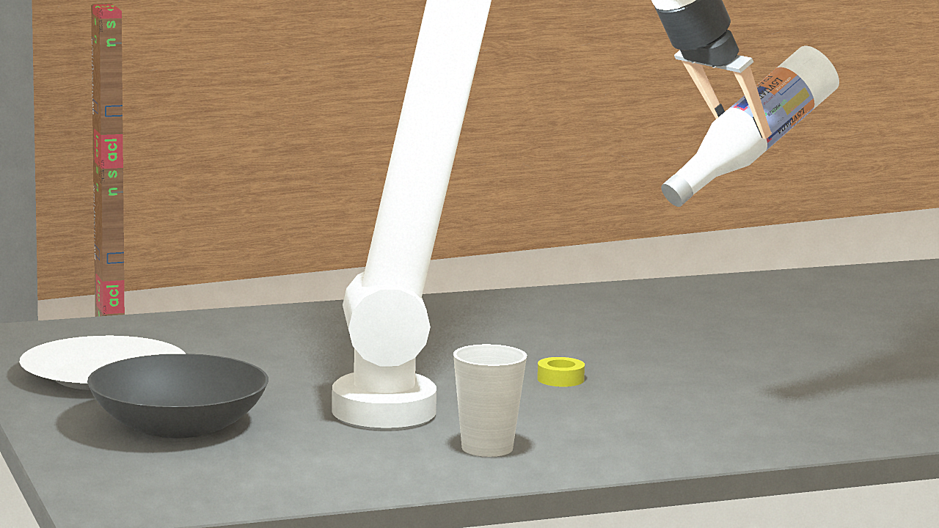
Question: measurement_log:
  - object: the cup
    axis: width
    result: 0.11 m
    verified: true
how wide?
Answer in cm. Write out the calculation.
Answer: True span = 11.0 cm (your figure)
So the width is 11.0 cm.
